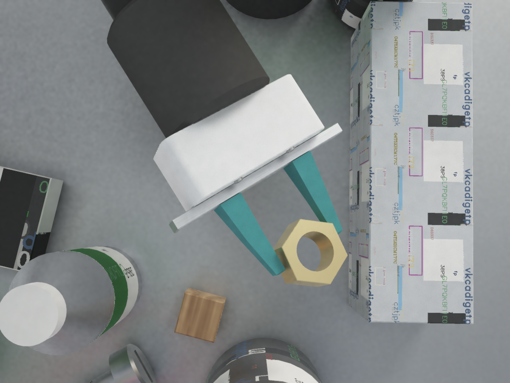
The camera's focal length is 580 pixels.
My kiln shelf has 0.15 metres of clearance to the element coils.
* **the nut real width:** 0.039 metres
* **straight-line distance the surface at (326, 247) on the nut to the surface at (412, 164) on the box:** 0.091 metres
